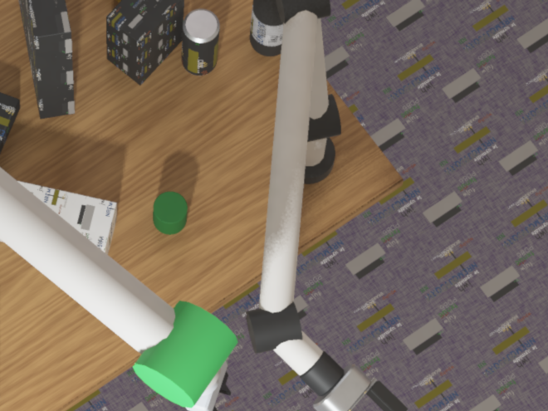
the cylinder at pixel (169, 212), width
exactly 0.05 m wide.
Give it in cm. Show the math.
Actual size = 5.0 cm (as stated)
So the width is 5.0 cm.
